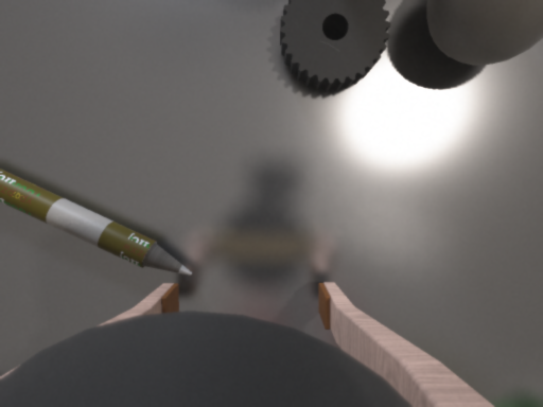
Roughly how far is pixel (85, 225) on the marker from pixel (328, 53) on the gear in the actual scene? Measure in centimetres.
Around 12.8cm.

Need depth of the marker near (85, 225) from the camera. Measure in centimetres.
About 15.1cm from the camera.

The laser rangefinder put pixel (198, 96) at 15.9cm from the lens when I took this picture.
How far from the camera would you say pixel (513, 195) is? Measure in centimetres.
It's 16cm away.

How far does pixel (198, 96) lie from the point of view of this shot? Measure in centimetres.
15.9cm, as you mentioned.

